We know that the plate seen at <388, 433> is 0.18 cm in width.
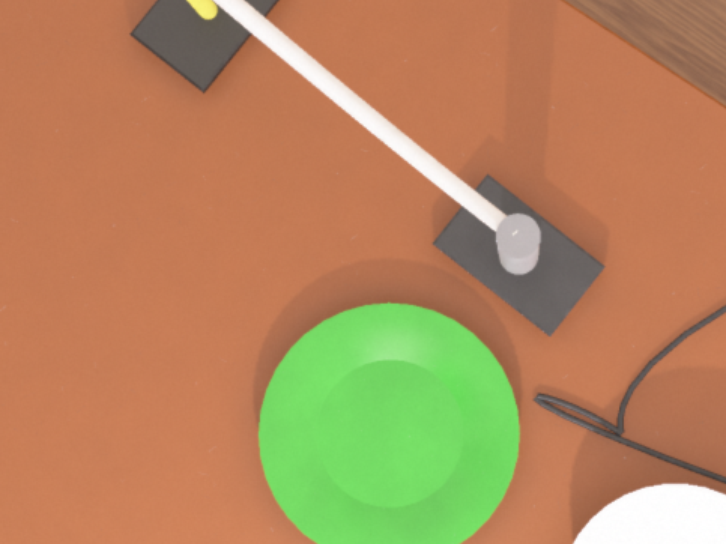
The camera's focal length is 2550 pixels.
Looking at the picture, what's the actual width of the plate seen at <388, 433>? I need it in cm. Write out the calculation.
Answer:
0.18 cm can't be right, so I'll go by the picture.
Depth ≈ 181.8 cm
Endpoints: (296, 526), (480, 342)
Size in pixels = √((480 − 296)² + (526 − 342)²) = 260 px
Physical size = depth × size in pixels ÷ focal length = 181.8 × 260 ÷ 2550 = 18.5 cm
